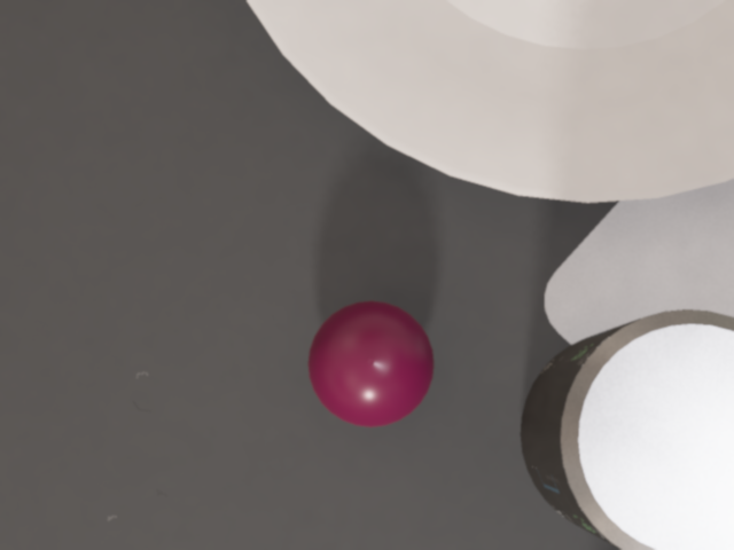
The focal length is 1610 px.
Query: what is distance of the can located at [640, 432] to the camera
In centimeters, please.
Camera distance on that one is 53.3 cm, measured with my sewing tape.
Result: 53.3 cm
